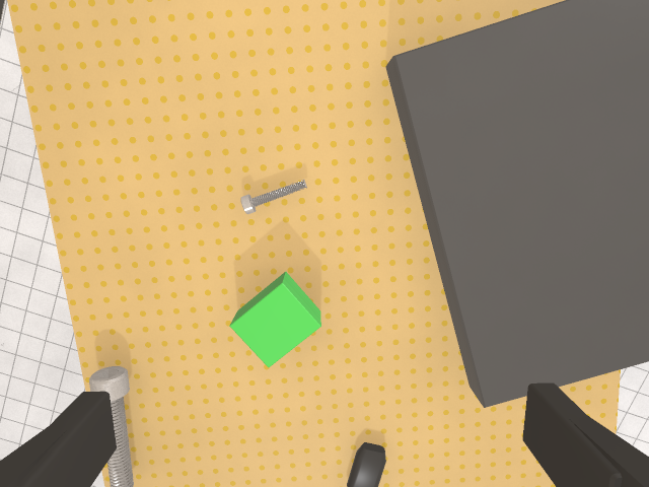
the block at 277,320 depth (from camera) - 205 mm
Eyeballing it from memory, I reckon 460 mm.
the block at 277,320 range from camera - 205 mm
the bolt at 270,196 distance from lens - 209 mm
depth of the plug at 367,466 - 237 mm
